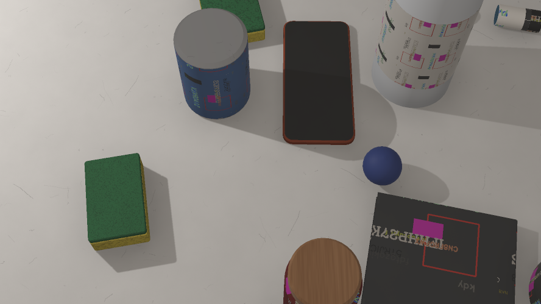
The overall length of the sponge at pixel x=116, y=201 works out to 90 millimeters.
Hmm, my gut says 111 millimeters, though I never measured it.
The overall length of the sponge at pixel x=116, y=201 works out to 90 millimeters.
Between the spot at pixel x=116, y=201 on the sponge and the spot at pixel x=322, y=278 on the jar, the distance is 249 millimeters.
